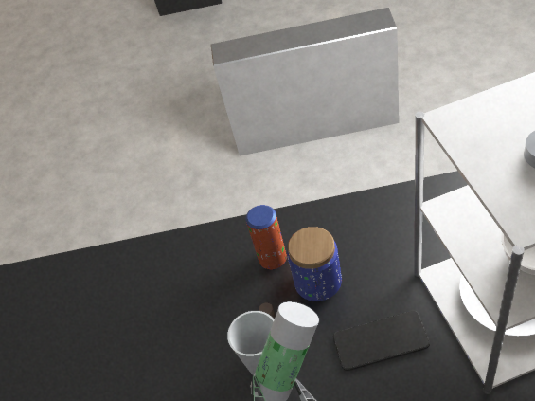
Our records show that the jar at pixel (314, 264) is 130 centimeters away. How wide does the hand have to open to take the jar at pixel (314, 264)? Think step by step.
Distance = 130.0 cm (from the question)
Edges: (290, 268), (338, 259)
Span in pixels = sqrt((338 - 290)**2 + (268 - 259)**2) = 49 px
Focal length ~ 680 px
True span = distance * span in pixels / focal length = 130.0 * 49 / 680 = 9.4 cm
